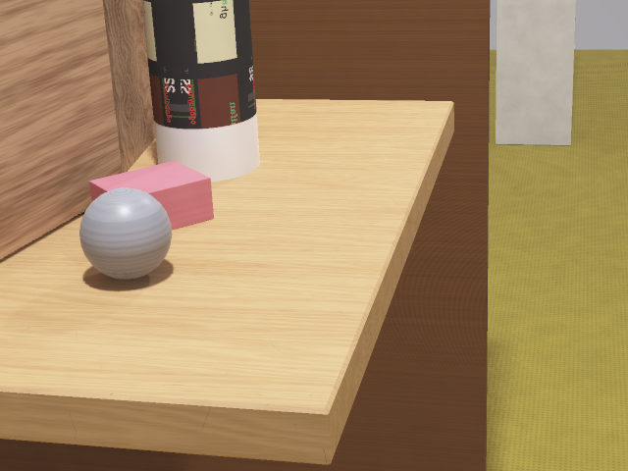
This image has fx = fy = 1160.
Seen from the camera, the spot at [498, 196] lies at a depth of 343 cm.
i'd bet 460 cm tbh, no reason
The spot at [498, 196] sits 343 cm from the camera.
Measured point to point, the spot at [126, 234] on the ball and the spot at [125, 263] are 1.8 cm apart.
